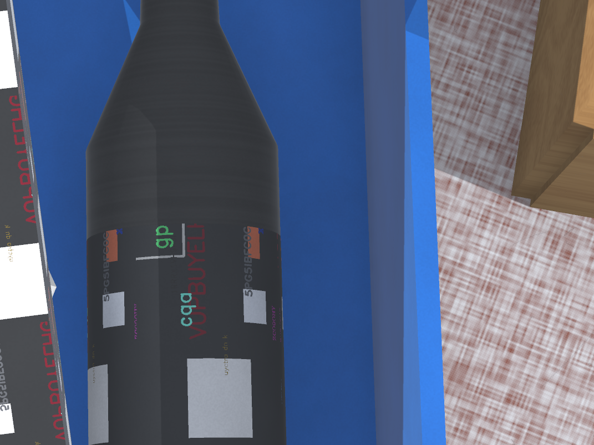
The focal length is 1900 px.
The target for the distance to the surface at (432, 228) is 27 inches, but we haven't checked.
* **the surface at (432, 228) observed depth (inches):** 24
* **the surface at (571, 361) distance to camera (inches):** 31
